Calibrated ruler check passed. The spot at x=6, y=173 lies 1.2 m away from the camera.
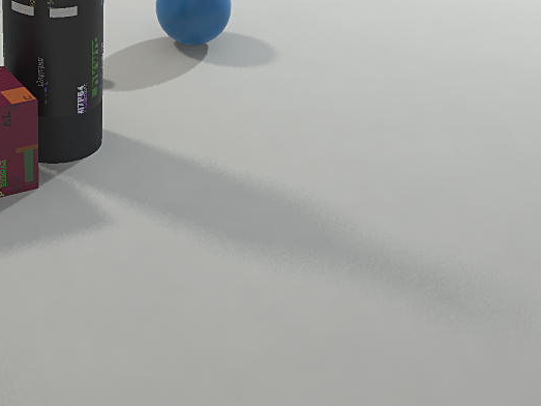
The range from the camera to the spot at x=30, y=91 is 1.227 m.
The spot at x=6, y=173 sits 1.2 m from the camera.
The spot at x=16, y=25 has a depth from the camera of 1.206 m.
